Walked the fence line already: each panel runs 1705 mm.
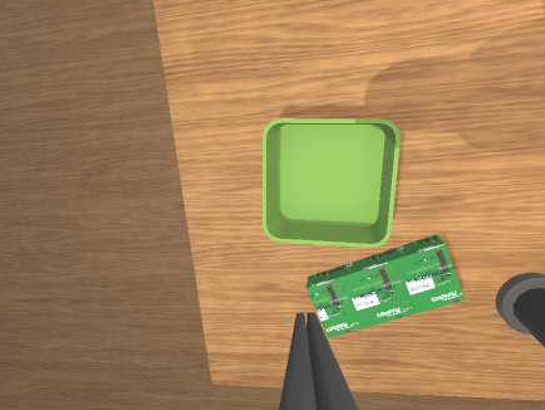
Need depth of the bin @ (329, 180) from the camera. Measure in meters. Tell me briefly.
The distance from the camera to the bin @ (329, 180) is 0.47m.

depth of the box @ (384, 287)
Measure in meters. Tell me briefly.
Along the camera's viewing axis, the box @ (384, 287) is 0.453m out.

